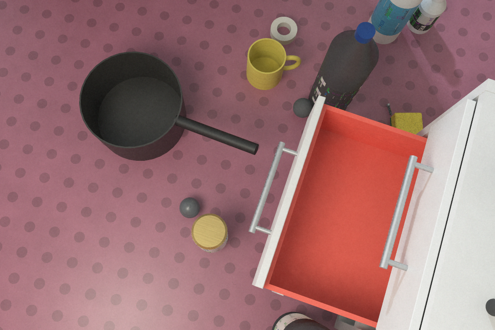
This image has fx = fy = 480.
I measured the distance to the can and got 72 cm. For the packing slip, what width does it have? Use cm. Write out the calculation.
Depth = 72.0 cm (your figure)
Edges: (191, 233), (227, 233)
Apparent size = 227 − 191 = 36 px
Actual size = depth × apparent size ÷ focal length = 72.0 × 36 ÷ 480 = 5.4 cm
